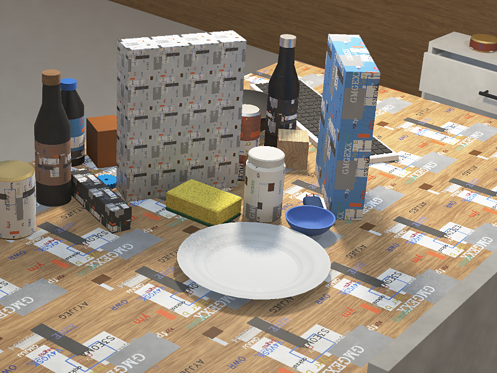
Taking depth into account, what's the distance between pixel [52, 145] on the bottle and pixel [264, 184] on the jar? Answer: 0.36 m.
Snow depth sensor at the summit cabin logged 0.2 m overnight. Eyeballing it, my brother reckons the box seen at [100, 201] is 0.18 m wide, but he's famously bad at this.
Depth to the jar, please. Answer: 1.72 m.
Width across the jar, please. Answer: 0.06 m.
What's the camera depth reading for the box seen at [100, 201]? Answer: 1.71 m.
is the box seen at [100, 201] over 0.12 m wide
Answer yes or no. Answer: No.
